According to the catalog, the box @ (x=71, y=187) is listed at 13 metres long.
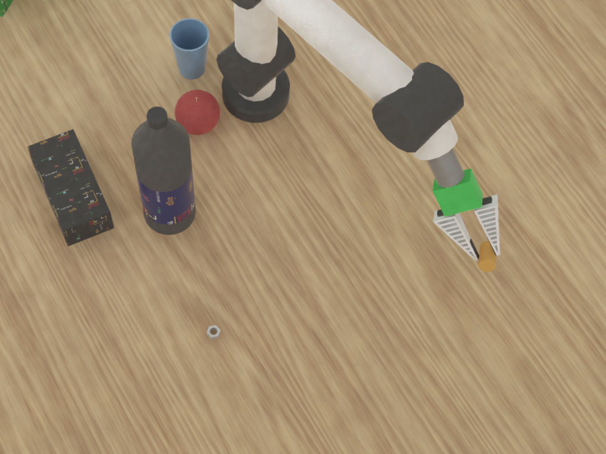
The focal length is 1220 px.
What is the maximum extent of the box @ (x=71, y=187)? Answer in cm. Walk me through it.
13 metres can't be right, so I'll go by the picture.
Distance from the camera: about 202.4 cm
Opposite edges: (50, 137), (92, 236)
Size in pixels = sqrt((92 - 50)^2 + (236 - 137)^2) = 108 px
Real size = distance from the camera * size in pixels / focal length = 202.4 * 108 / 1220 = 17.9 cm
